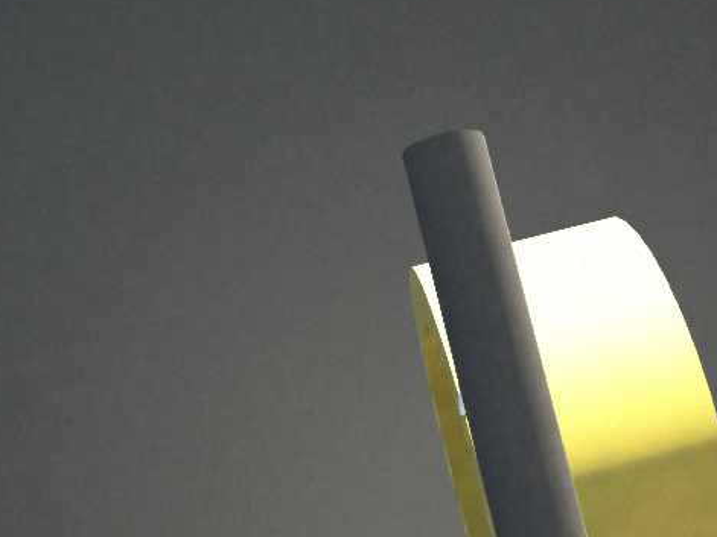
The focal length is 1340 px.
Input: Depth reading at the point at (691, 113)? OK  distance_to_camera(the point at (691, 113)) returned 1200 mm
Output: 1200 mm
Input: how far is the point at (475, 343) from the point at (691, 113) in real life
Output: 1101 mm
